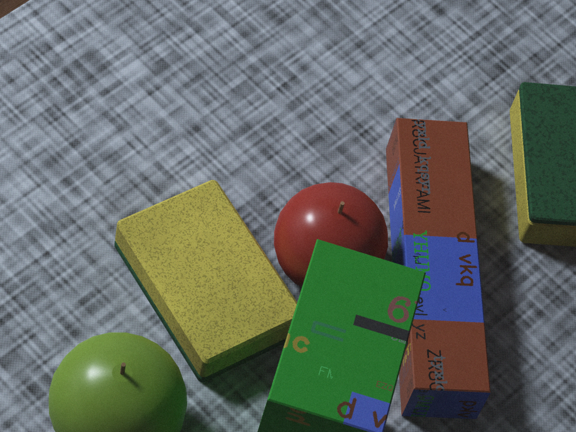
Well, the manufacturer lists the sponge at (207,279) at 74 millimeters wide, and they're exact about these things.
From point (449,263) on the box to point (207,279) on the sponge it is 147 millimeters.
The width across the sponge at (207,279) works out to 74 millimeters.
